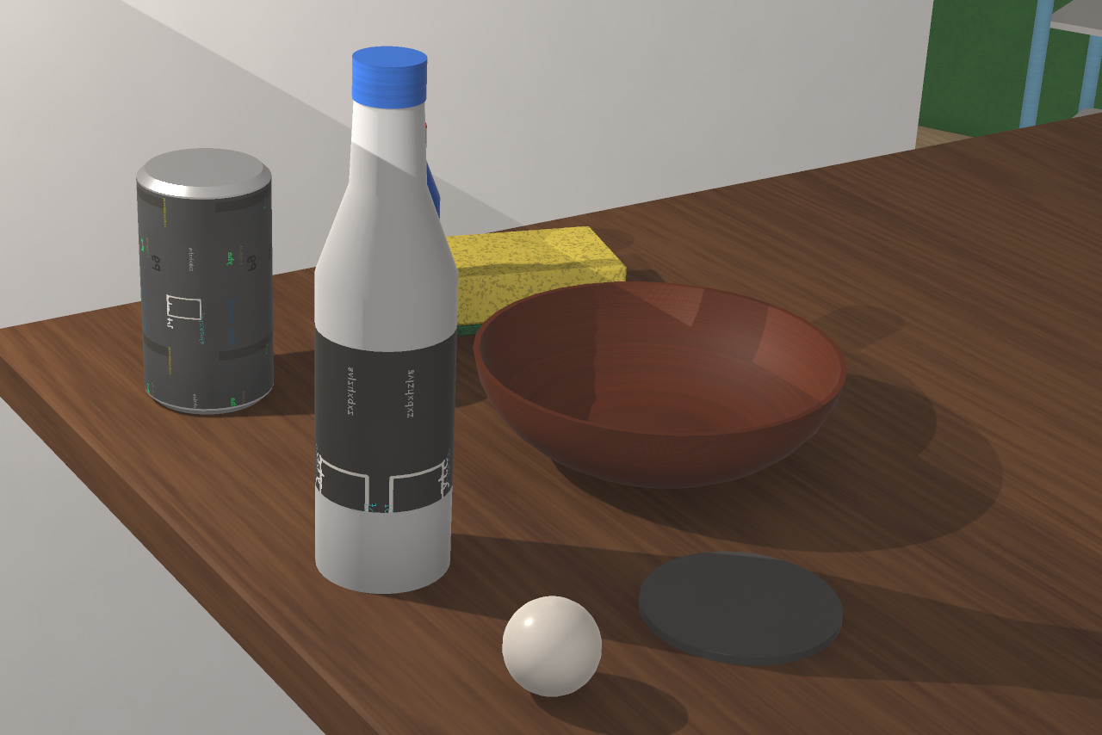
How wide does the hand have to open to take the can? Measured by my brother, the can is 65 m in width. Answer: 65 m can't be right. It looks like about 65 mm.
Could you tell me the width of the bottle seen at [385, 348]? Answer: 59 mm
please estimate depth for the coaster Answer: 889 mm
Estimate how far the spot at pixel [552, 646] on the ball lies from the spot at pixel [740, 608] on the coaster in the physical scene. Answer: 117 mm
